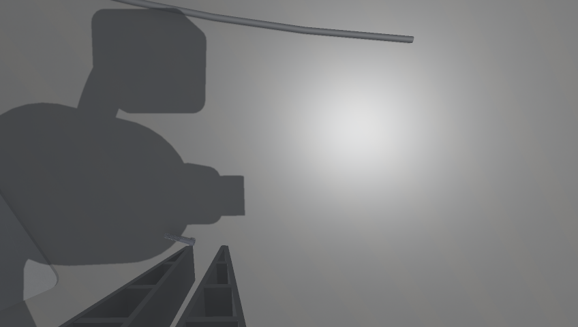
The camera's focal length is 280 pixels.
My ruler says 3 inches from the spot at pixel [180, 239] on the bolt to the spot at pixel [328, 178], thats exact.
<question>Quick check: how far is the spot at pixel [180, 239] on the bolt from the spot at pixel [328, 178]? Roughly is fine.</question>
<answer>3 inches</answer>
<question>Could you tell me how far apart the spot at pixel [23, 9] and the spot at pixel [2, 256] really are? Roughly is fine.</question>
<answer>~5 inches</answer>
